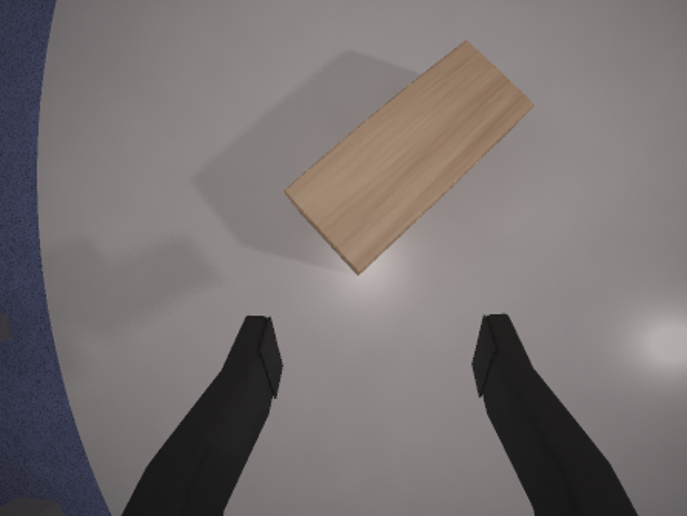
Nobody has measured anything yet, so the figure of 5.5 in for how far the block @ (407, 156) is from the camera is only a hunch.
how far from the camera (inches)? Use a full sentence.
In camera coordinates, the block @ (407, 156) has a depth of 6.8 in.

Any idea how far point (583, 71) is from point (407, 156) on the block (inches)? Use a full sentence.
The segment joining point (407, 156) on the block and point (583, 71) has a length of 6.8 in.

